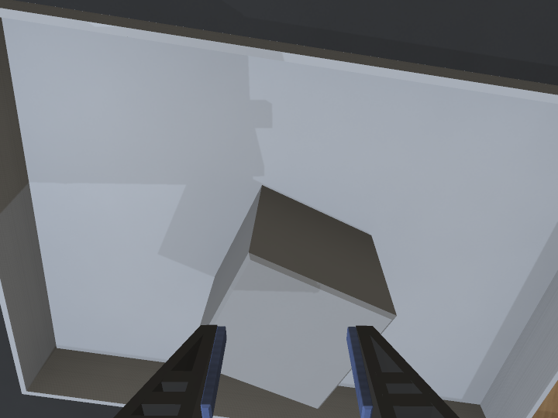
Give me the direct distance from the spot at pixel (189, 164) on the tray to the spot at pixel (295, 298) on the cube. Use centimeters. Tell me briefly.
Looks like 7.5 cm.
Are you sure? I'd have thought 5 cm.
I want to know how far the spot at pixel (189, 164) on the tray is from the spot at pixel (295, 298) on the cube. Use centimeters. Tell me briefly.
About 7.5 cm.
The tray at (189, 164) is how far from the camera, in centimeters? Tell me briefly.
16.6 cm or so.
